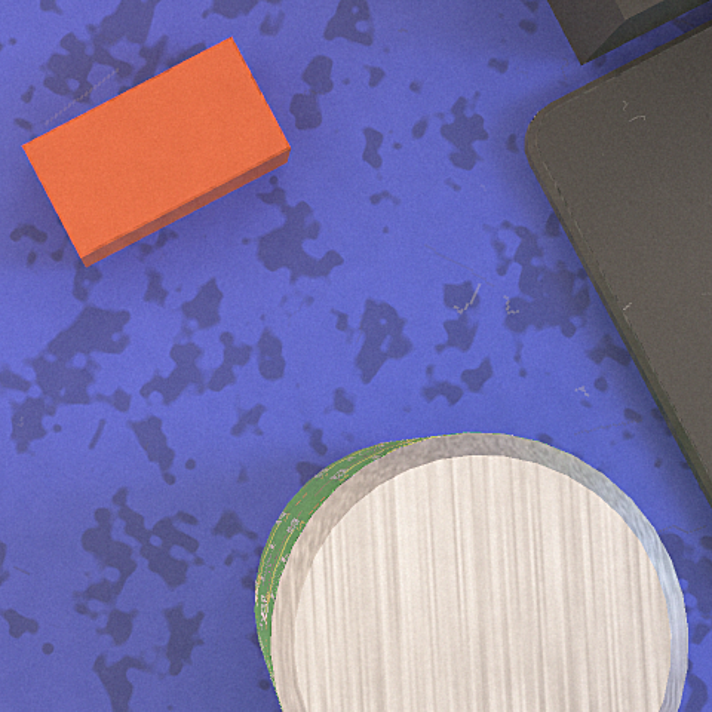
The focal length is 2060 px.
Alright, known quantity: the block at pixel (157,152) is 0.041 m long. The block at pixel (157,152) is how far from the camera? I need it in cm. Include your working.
Physical span = 4.1 cm (from the question)
Opposite edges: (53, 206), (262, 97)
Apparent span = sqrt((262 - 53)**2 + (206 - 97)**2) = 236 px
Depth = focal length * physical span / apparent span = 2060 * 4.1 / 236 = 35.8 cm
